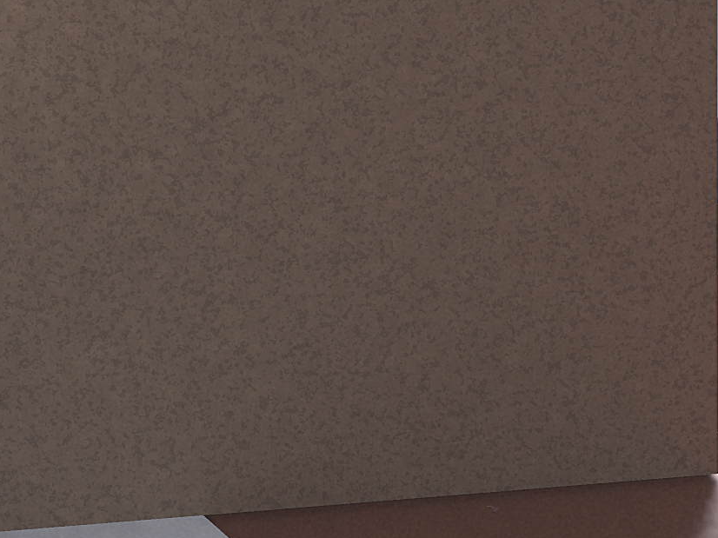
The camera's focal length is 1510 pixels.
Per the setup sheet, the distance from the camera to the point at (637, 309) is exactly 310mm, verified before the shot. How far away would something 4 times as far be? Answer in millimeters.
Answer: 1240 millimeters
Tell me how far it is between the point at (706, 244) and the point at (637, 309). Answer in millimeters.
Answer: 19 millimeters
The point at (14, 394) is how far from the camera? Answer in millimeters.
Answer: 297 millimeters
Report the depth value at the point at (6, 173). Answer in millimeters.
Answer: 289 millimeters
